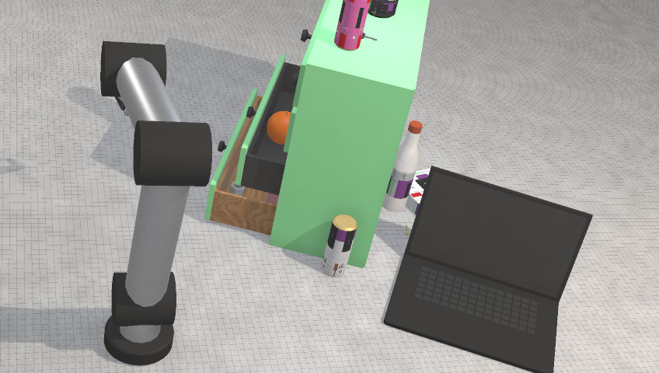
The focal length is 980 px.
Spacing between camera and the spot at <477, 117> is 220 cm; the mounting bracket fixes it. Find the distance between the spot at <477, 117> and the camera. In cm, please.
220 cm
